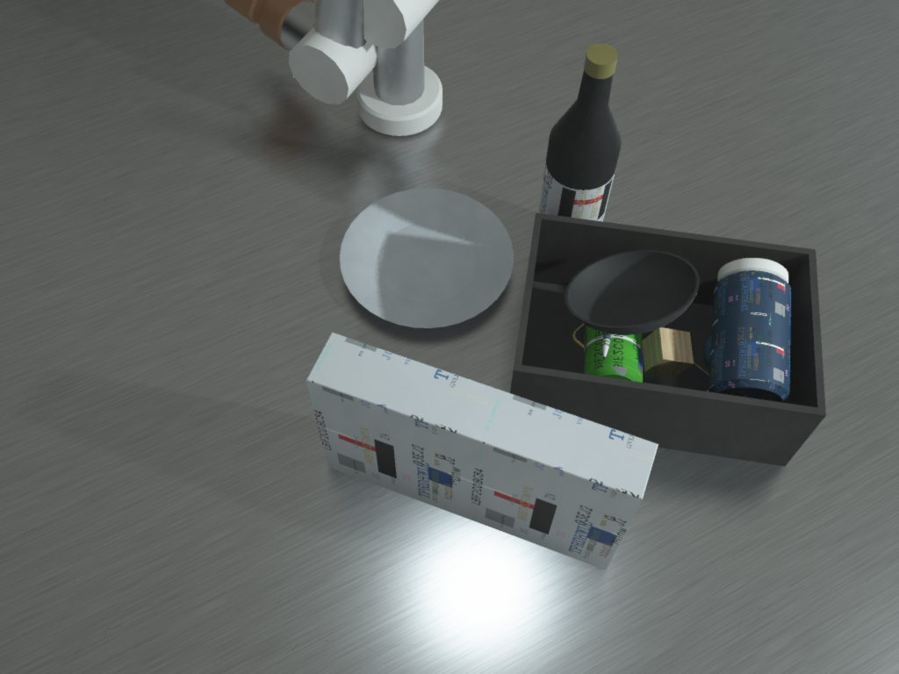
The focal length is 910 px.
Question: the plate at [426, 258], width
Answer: My estimate is 206 millimeters.

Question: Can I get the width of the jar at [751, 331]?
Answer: Close to 75 millimeters.

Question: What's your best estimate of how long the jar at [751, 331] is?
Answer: Probably 147 millimeters.

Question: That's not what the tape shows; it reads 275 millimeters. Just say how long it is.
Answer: 275 millimeters end to end.

